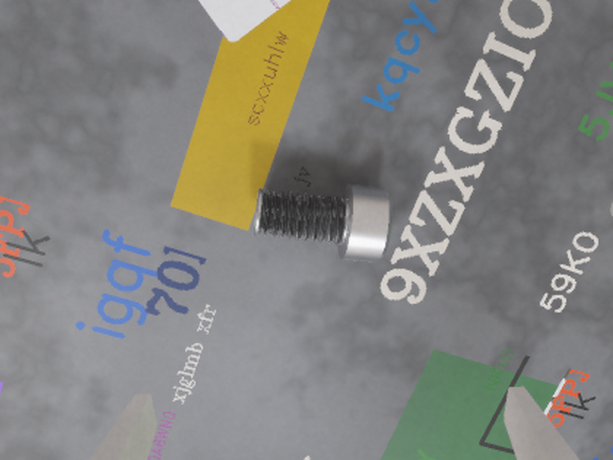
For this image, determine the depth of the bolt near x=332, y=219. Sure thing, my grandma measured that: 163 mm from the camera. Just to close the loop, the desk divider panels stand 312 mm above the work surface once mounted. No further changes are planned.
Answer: 163 mm.
